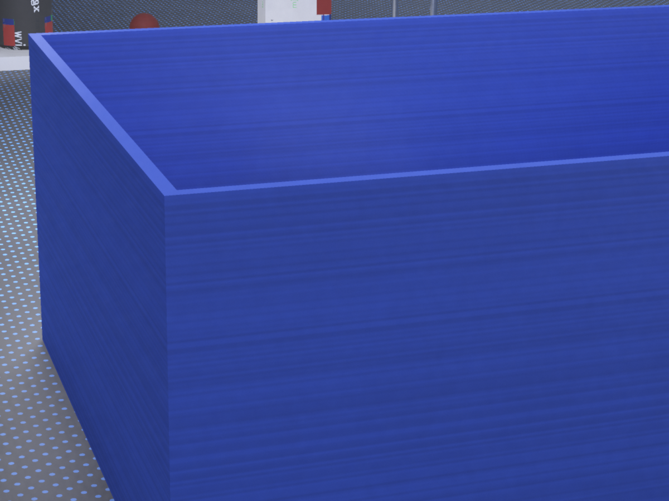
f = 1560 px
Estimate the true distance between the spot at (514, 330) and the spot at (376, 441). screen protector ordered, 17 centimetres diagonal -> 8.7 centimetres
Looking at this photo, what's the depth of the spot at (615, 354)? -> 79.3 centimetres
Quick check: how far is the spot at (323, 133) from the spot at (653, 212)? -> 39.8 centimetres
